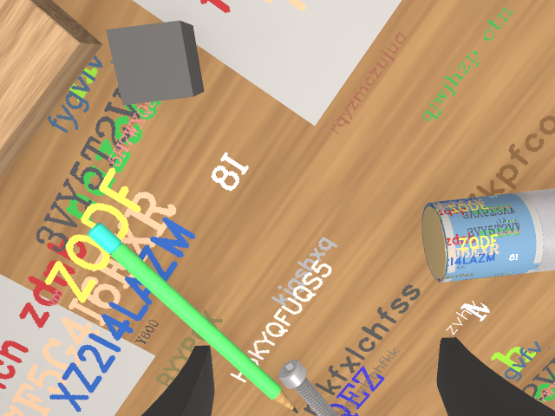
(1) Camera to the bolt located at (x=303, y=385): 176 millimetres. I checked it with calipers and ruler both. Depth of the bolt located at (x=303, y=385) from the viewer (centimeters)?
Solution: 17.6 cm.
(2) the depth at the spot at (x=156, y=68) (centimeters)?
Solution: The depth is 12.7 cm.
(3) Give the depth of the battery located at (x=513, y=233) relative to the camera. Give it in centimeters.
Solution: Depth: 13.7 cm.
